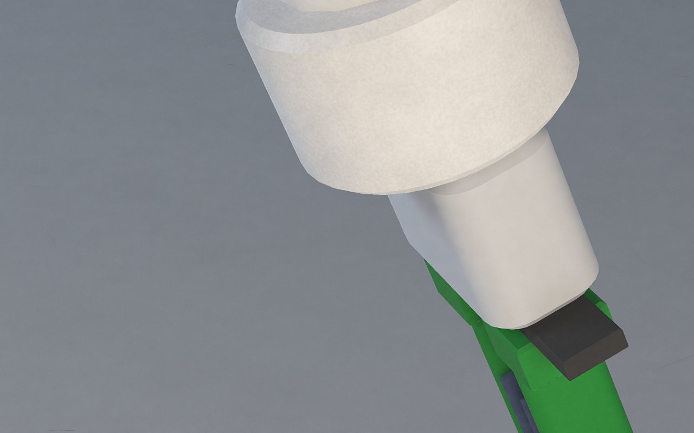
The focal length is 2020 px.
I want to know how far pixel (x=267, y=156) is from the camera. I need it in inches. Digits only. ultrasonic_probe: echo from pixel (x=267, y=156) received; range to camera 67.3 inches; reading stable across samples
67.3
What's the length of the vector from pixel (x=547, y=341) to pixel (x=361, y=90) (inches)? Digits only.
3.6
